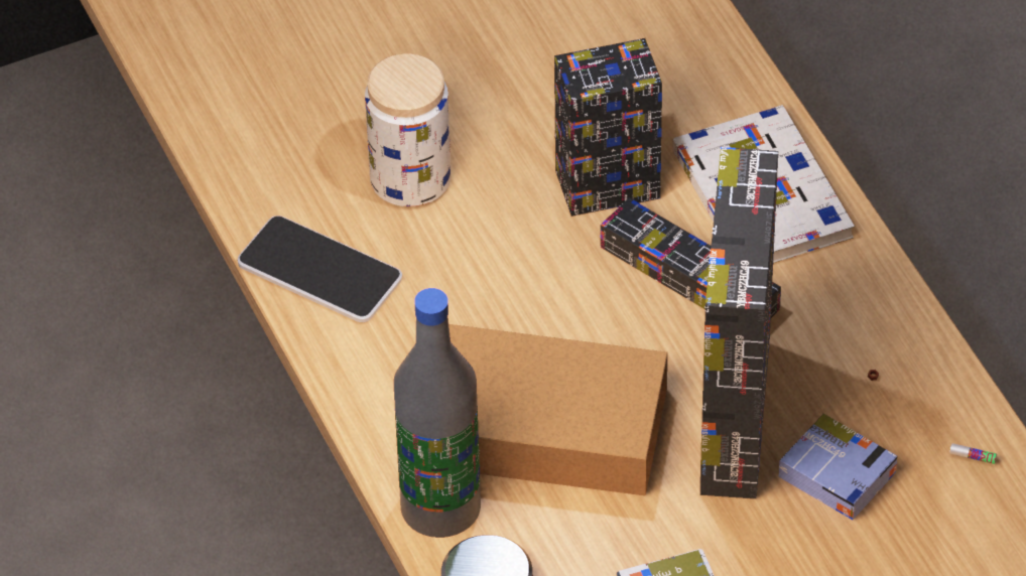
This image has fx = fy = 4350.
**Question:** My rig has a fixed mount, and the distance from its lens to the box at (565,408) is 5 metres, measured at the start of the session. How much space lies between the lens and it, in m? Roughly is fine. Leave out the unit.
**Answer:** 5

